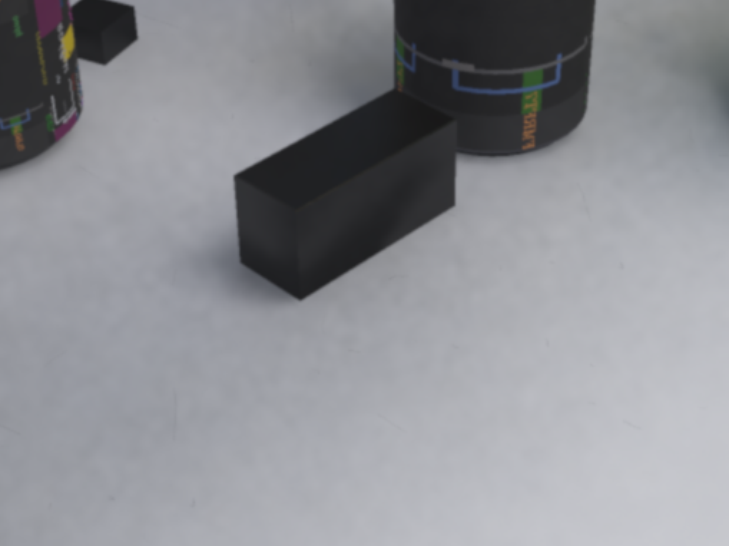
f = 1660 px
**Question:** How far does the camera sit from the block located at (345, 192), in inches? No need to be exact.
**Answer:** 21 in.

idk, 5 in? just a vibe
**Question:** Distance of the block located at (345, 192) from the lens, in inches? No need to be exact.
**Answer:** 21 in.

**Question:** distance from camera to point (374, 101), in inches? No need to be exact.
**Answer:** 23 in.

